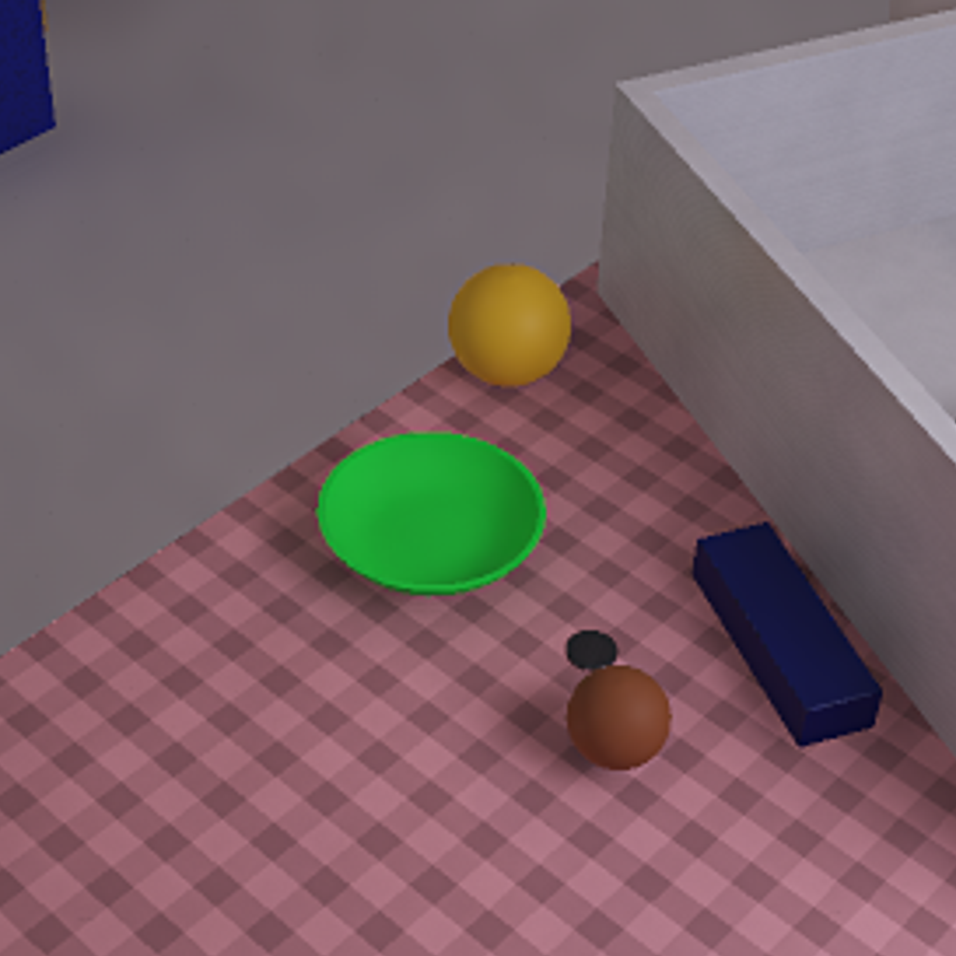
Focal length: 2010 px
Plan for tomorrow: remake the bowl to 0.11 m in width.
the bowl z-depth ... 0.868 m
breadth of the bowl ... 0.095 m
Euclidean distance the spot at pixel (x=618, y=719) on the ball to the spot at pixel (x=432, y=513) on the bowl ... 0.159 m
